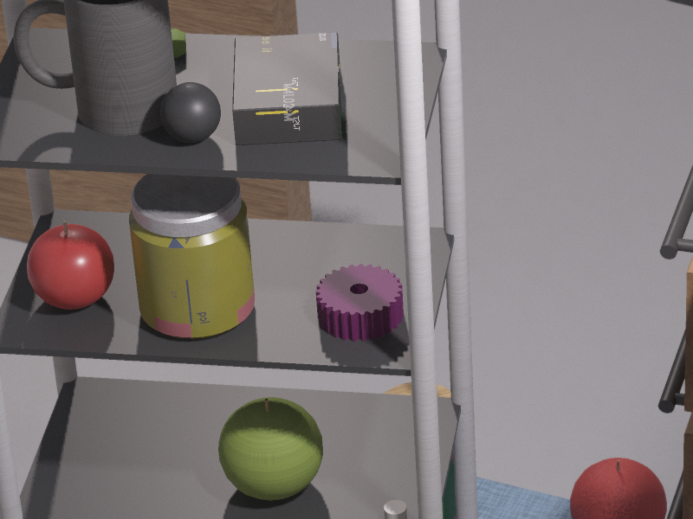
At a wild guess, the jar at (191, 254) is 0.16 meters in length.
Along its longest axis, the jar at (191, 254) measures 0.11 meters.
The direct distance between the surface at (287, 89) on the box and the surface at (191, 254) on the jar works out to 0.13 meters.
